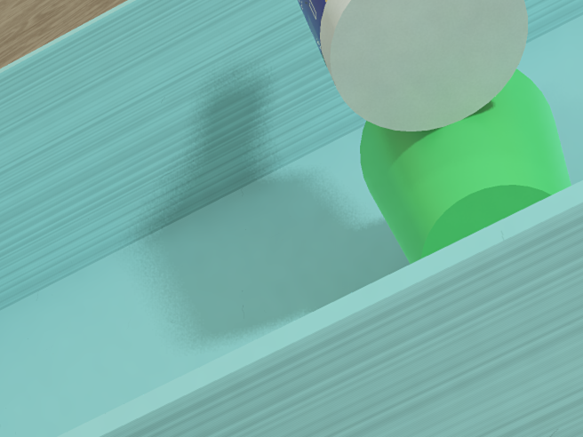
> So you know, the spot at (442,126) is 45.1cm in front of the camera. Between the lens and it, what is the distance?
45.1cm.
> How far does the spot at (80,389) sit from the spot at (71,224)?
13.5cm.
